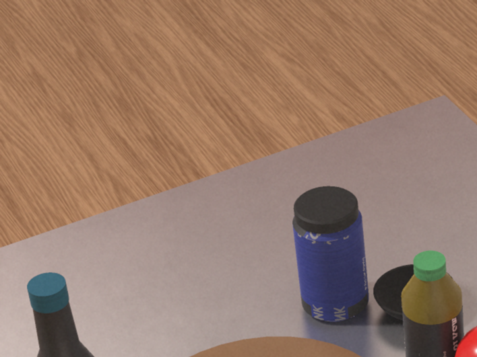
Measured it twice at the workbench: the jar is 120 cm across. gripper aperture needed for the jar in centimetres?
I think there's been a mix-up: it looks like 7 cm, not 120 cm.

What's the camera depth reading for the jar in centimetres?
189 cm

